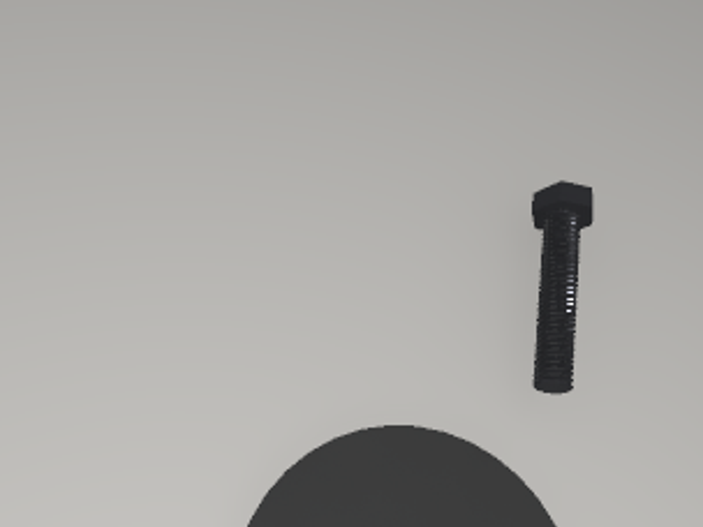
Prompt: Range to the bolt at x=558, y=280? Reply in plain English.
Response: Estimated at 20 cm.

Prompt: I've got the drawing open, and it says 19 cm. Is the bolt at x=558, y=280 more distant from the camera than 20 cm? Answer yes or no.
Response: no

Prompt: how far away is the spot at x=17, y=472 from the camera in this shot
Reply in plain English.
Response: The depth is 15 cm.

